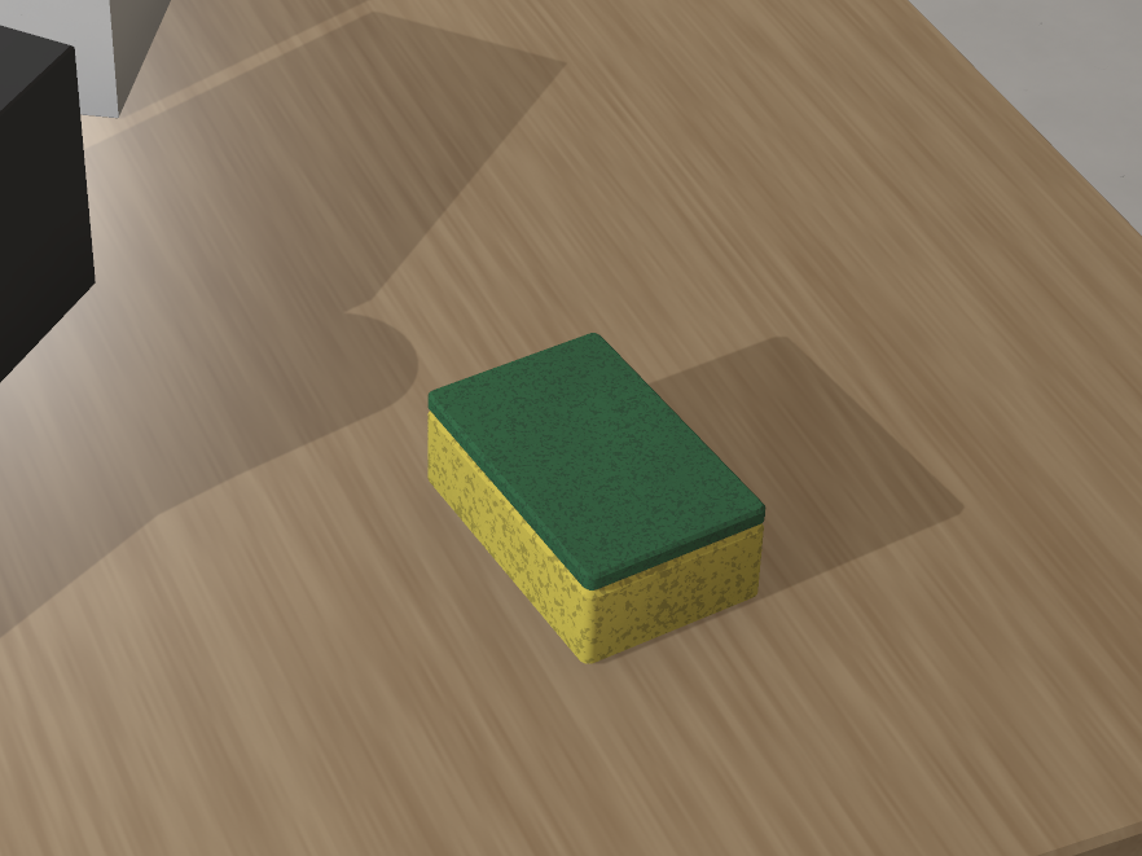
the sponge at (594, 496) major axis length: 94 millimeters
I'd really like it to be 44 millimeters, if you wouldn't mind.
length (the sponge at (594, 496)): 94 millimeters
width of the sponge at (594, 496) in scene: 65 millimeters
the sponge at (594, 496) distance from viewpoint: 799 millimeters
